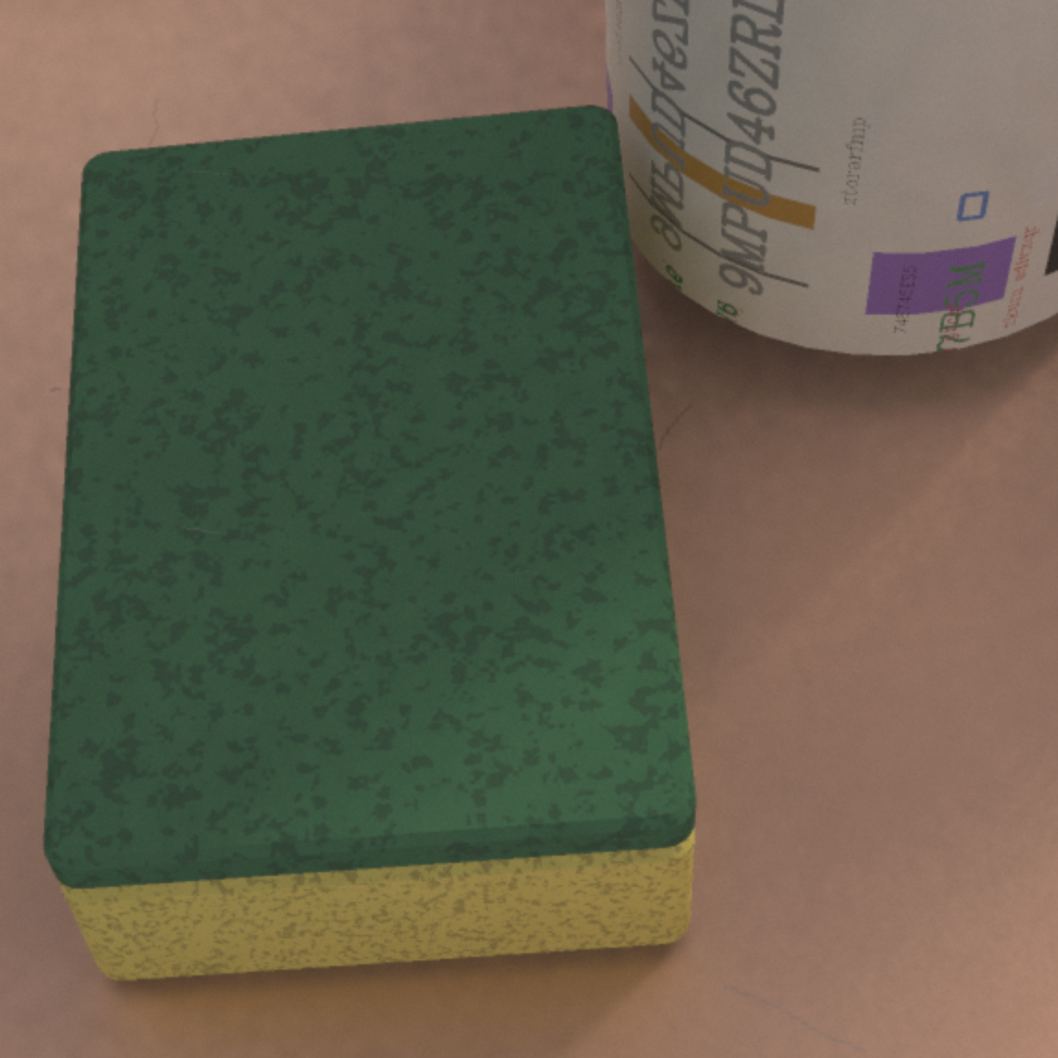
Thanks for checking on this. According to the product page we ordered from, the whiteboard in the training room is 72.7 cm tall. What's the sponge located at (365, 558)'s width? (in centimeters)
Roughly 6.6 cm
